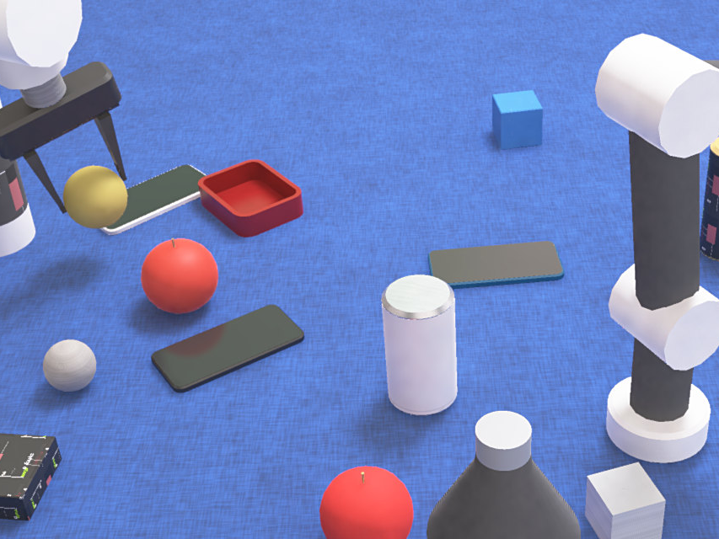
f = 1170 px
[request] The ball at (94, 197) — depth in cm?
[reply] 126.9
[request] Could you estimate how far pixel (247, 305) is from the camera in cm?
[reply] 126.5
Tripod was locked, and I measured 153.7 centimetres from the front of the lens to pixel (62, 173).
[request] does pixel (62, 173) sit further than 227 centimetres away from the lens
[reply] Nope
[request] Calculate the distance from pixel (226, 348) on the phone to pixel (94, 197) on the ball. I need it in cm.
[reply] 23.3
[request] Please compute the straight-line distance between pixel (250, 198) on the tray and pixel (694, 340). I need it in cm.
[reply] 65.3
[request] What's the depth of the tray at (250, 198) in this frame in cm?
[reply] 144.4
